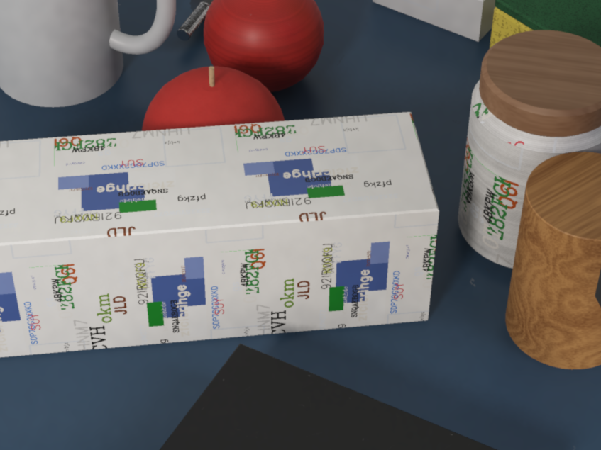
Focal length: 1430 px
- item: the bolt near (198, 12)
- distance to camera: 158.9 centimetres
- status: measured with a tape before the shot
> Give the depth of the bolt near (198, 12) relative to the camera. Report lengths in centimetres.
The camera is 158.9cm from the bolt near (198, 12).
